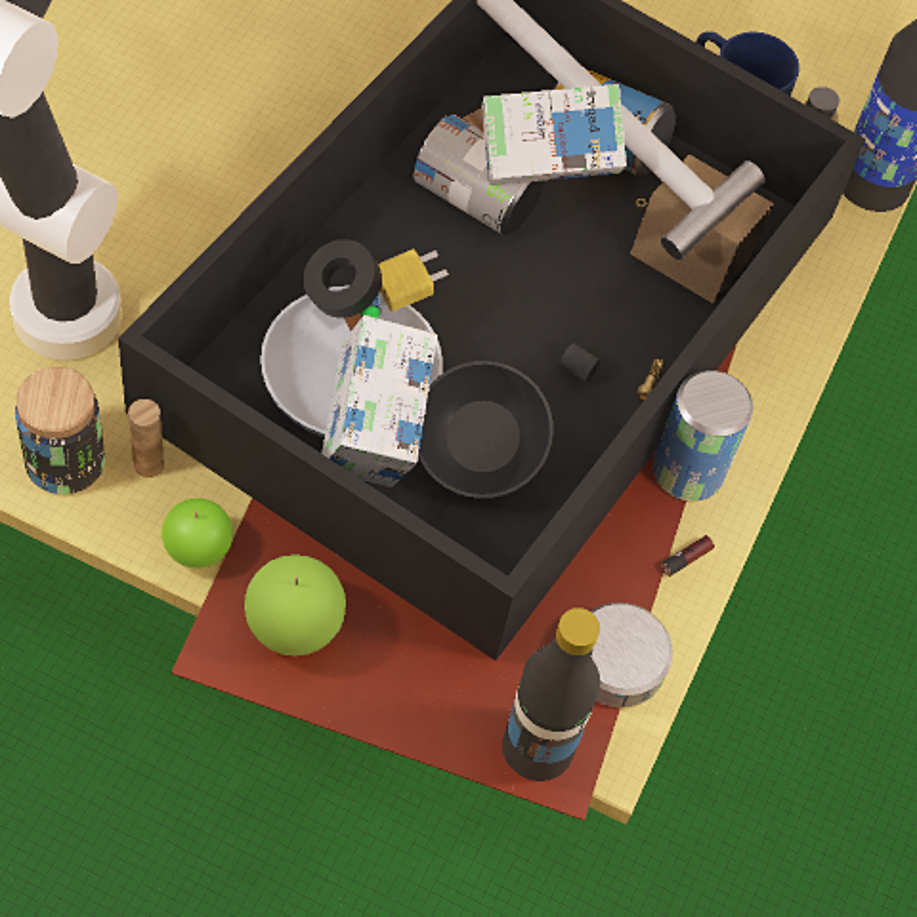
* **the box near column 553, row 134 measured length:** 0.4 ft.
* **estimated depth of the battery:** 5.5 ft.
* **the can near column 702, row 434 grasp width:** 0.2 ft.
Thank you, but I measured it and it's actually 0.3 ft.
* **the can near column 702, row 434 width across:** 0.3 ft.
